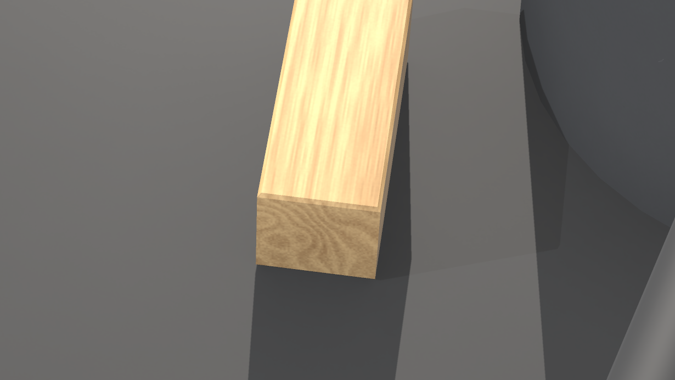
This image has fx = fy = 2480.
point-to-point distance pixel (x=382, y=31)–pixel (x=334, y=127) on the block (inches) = 1.3
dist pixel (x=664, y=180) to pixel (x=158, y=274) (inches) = 5
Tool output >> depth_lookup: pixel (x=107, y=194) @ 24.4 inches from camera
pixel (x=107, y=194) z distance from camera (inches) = 24.4
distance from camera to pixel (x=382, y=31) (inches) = 24.4
